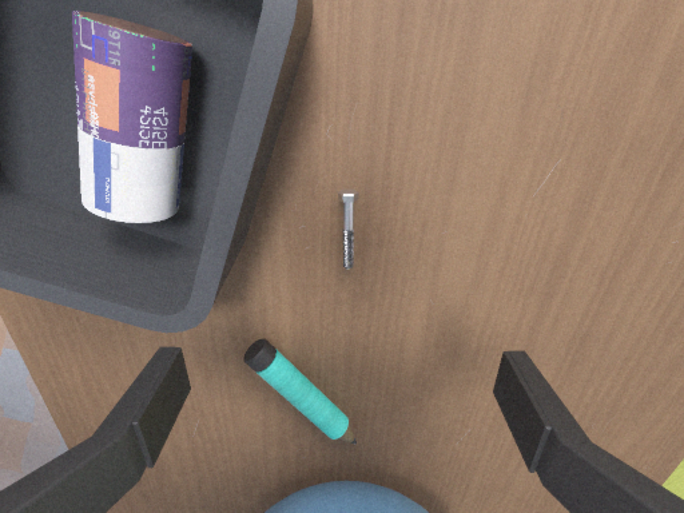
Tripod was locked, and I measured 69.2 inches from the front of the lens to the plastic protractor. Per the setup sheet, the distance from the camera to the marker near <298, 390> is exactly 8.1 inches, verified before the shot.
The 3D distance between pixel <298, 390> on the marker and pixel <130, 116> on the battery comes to 6 inches.
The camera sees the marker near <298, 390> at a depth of 8.1 inches.
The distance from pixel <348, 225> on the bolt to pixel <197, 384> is 5.5 inches.
